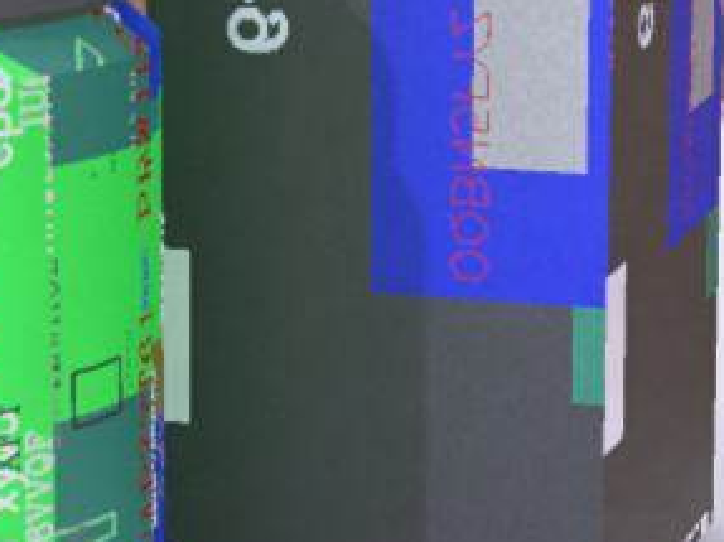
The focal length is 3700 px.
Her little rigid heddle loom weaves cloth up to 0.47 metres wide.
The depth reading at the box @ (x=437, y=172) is 0.495 metres.
